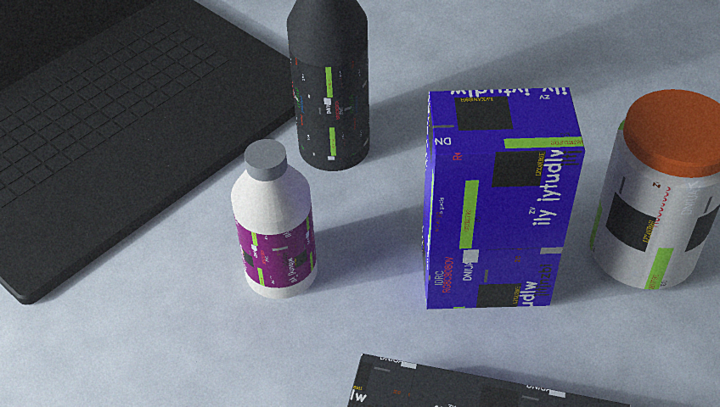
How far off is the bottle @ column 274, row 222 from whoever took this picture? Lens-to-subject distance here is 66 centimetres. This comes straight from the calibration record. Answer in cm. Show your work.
Distance from the camera ≈ 66.0 cm (as stated)
There's nothing to calculate: the depth is 66.0 cm.
